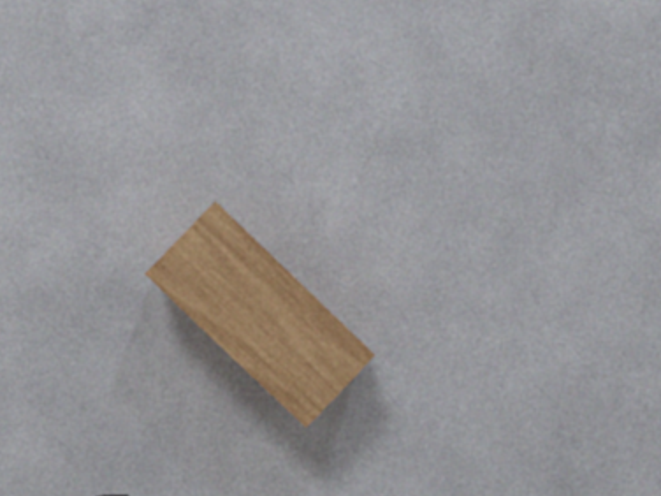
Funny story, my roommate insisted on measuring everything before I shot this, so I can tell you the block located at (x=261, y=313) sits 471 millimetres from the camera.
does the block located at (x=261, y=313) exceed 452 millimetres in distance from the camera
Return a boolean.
true
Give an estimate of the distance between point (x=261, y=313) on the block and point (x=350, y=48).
approximately 191 millimetres
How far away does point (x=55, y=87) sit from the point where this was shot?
approximately 507 millimetres
